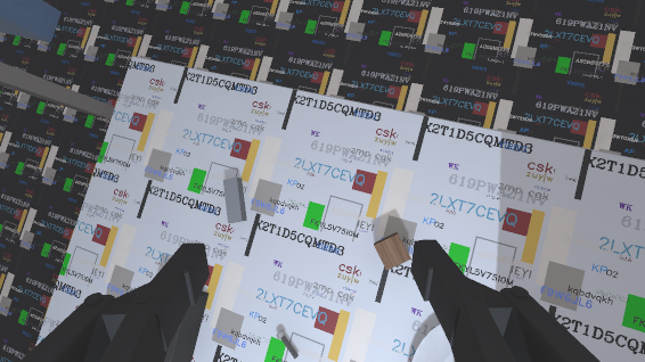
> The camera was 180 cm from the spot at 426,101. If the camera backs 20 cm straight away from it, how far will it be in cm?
200 cm
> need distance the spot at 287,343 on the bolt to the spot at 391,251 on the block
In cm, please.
~26.8 cm
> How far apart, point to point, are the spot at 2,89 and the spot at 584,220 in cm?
~372.9 cm
